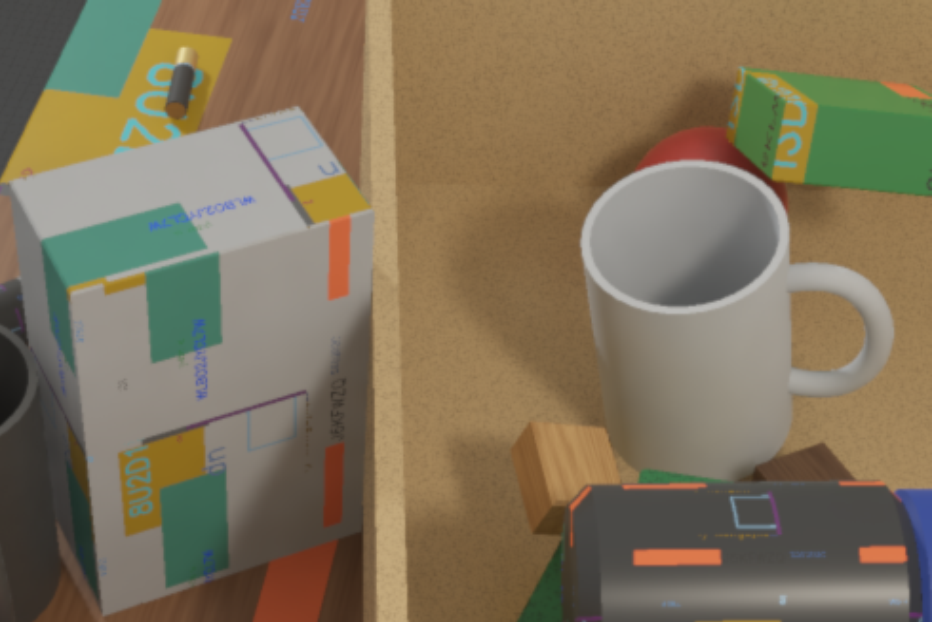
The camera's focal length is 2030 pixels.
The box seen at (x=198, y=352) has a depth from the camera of 0.668m.
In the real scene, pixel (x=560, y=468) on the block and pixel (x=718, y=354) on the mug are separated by 0.07m, point to point.
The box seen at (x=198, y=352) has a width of 0.115m.
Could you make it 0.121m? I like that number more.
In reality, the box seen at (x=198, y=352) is 0.115m wide.
